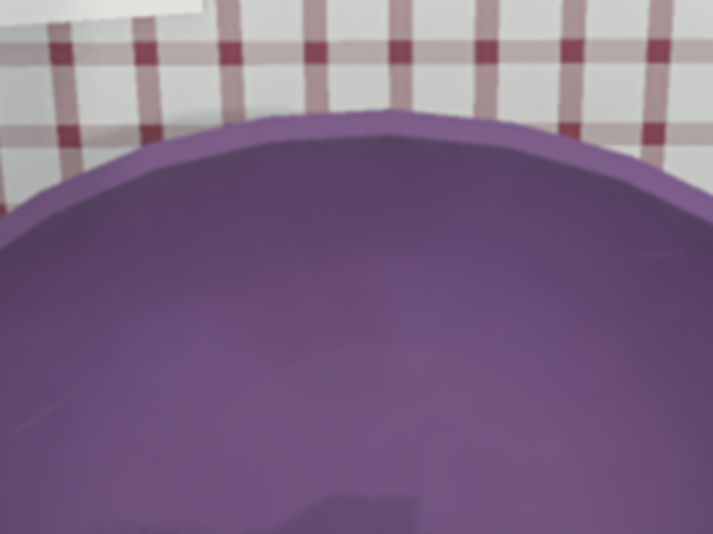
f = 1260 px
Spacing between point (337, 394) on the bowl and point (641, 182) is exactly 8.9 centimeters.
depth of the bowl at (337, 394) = 24.1 centimeters.
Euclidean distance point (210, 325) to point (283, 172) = 4.7 centimeters.
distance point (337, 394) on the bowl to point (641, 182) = 8.9 centimeters.
